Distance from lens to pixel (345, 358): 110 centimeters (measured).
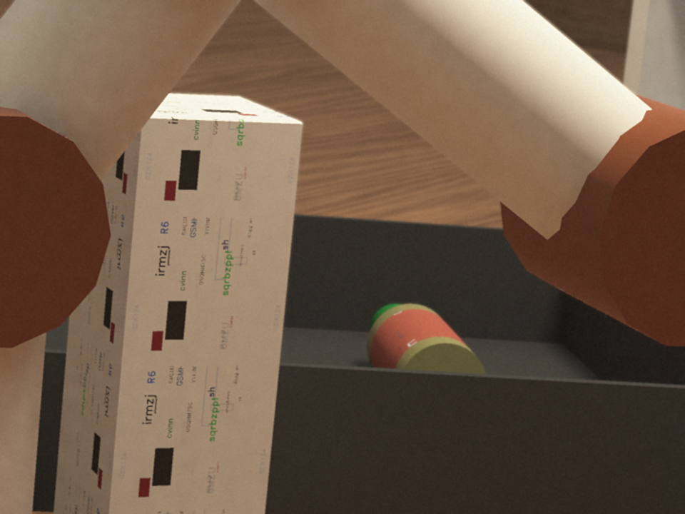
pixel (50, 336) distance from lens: 108 centimeters.
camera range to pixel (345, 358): 110 centimeters.
